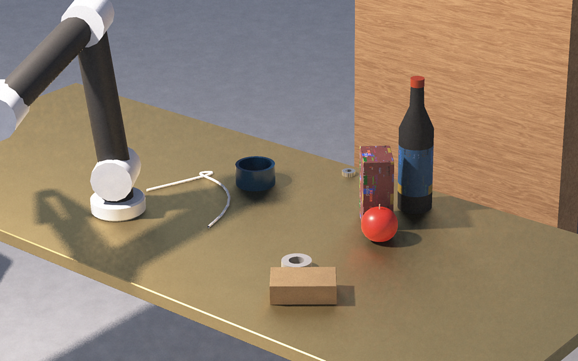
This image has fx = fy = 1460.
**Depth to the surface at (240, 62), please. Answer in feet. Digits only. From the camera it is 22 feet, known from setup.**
22

